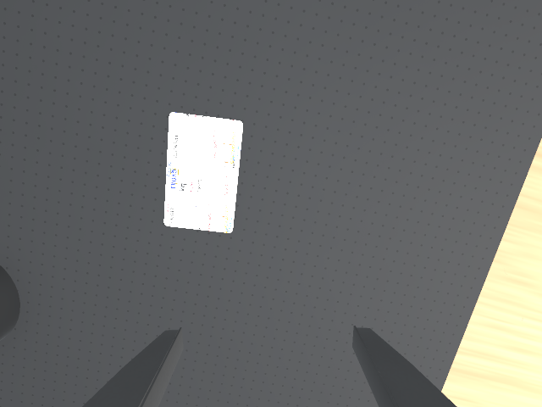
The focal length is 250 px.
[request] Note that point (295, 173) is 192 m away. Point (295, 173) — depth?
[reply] 192 m can't be right. It looks like about 192 millimeters.
